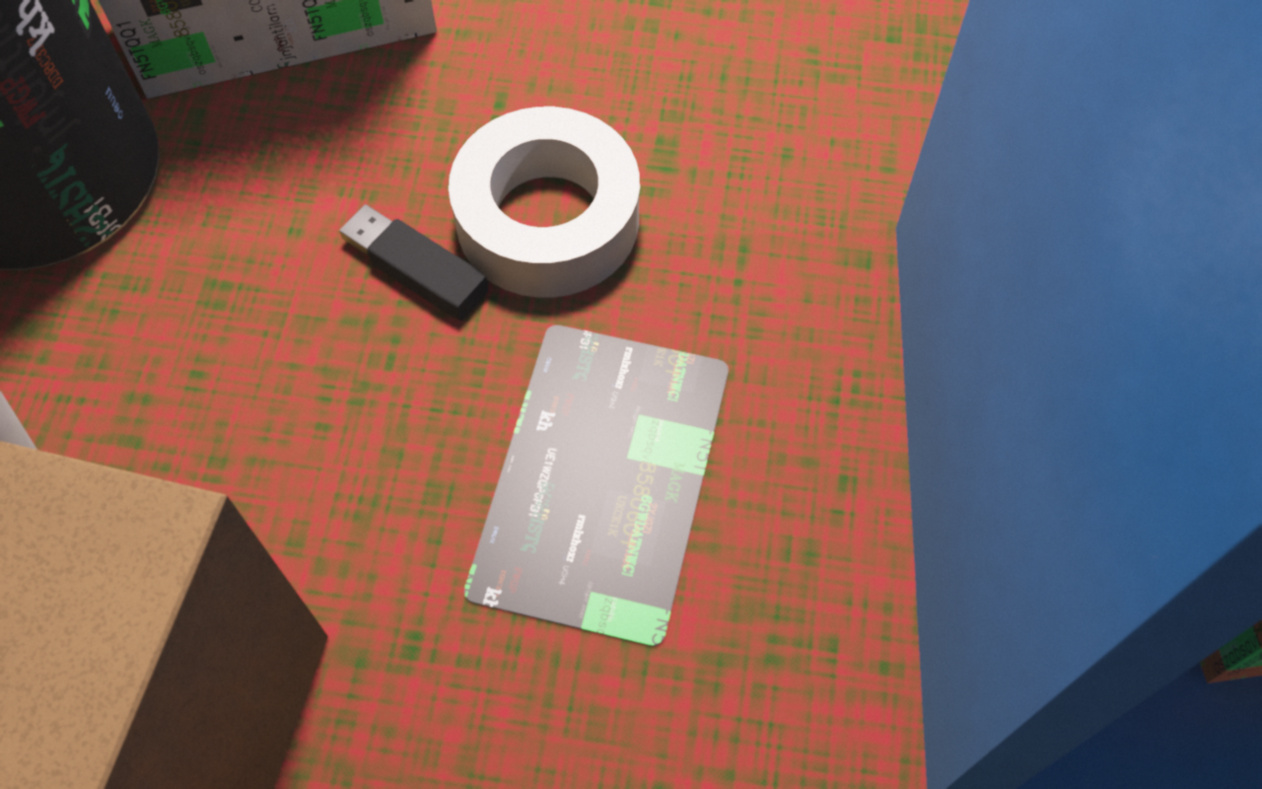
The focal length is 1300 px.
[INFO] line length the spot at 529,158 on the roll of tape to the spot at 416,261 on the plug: 48mm
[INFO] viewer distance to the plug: 377mm
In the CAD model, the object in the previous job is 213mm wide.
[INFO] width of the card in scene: 54mm
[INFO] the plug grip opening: 16mm
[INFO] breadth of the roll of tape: 54mm
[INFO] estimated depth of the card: 355mm
